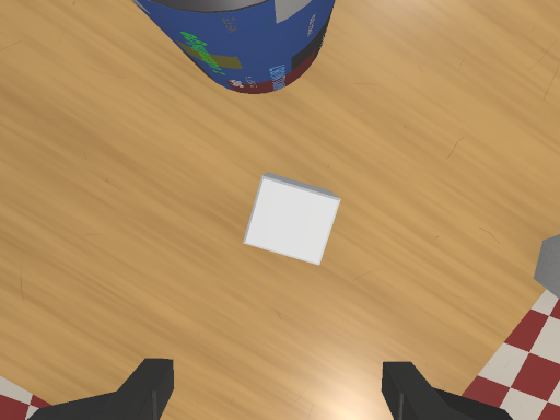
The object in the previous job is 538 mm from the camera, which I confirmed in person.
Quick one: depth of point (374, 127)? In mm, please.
184 mm.
